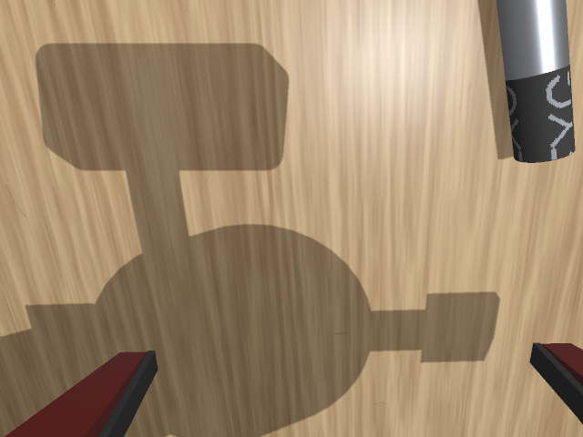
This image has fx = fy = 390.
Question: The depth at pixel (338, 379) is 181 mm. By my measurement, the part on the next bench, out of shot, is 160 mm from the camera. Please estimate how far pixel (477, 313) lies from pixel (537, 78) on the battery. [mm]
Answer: 98 mm.

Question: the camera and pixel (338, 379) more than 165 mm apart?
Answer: Yes.

